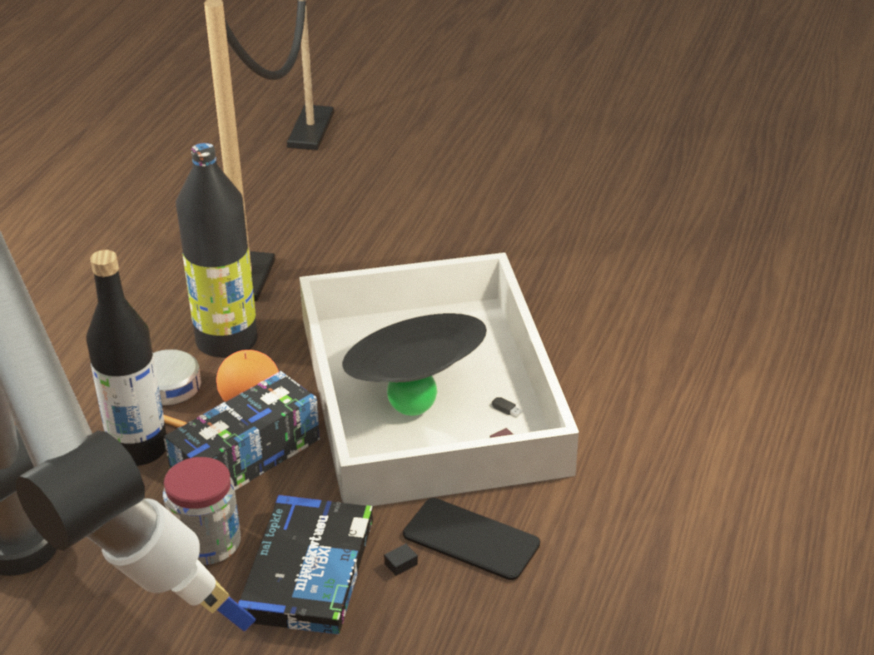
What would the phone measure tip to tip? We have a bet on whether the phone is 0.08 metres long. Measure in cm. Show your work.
Distance from the camera ≈ 180.8 cm
Endpoints: (413, 516), (529, 560)
Size in pixels = √((529 - 413)² + (560 - 516)²) = 124 px
Focal length ≈ 1480 px
Actual size = distance from the camera × size in pixels / focal length = 180.8 × 124 / 1480 = 15.1 cm
